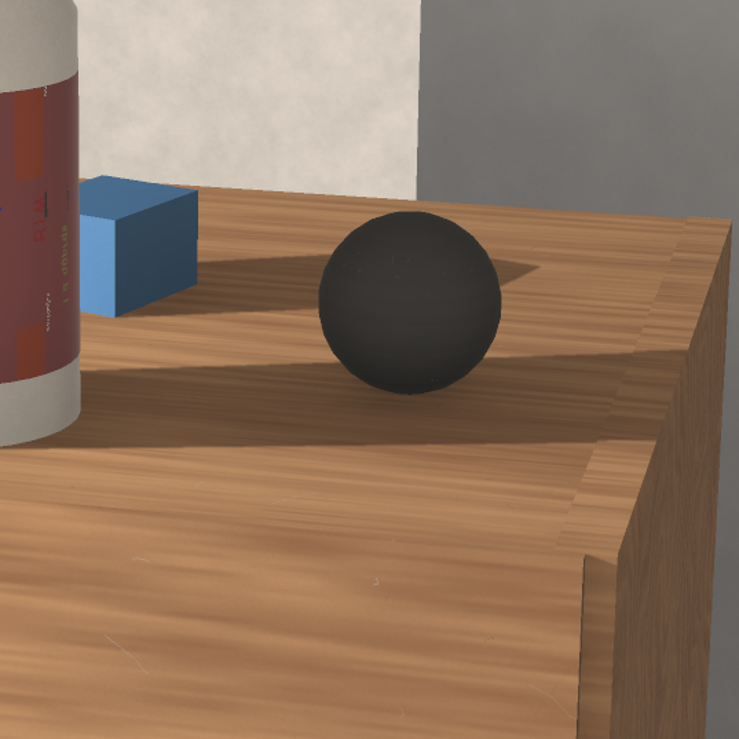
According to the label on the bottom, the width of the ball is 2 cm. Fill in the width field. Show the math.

Physical span = 2.0 cm (your figure)
So the width is 2.0 cm.
